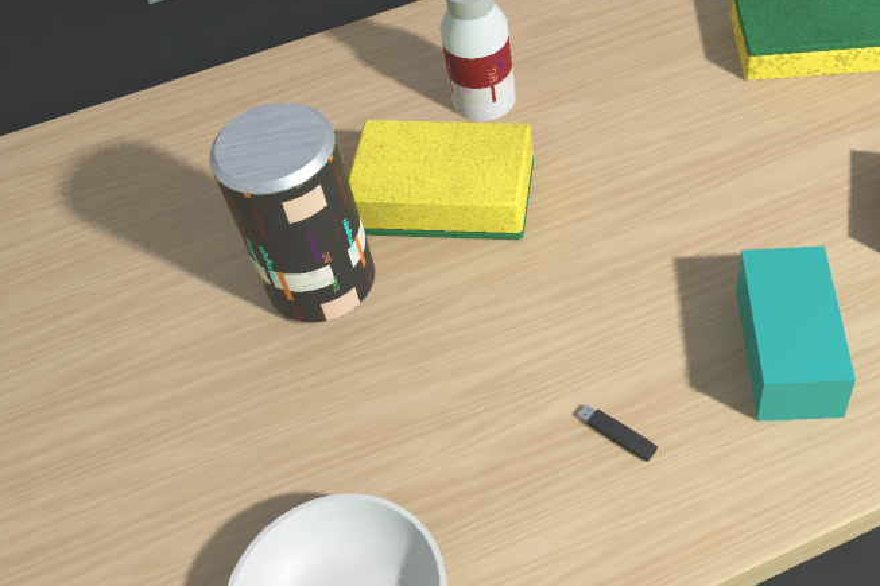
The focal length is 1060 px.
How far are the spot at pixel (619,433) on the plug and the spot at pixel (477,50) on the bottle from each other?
267 millimeters

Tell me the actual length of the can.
132 millimeters

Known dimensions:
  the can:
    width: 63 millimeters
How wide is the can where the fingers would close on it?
63 millimeters

